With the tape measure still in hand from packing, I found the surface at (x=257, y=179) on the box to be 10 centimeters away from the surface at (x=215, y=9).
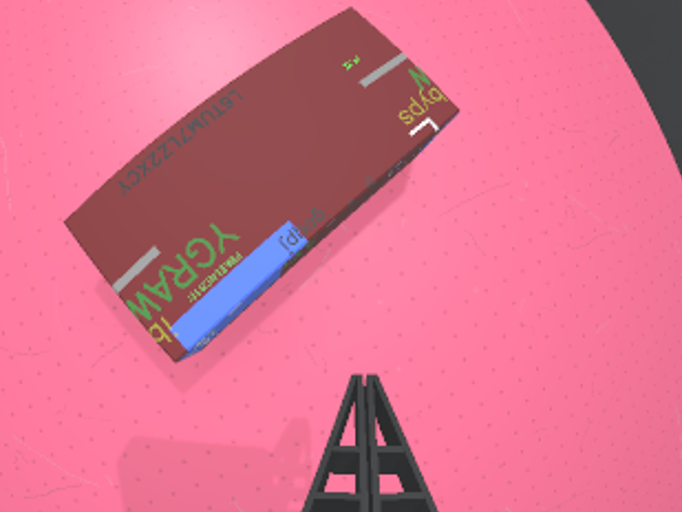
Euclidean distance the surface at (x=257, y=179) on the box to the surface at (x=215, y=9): 10 centimeters.
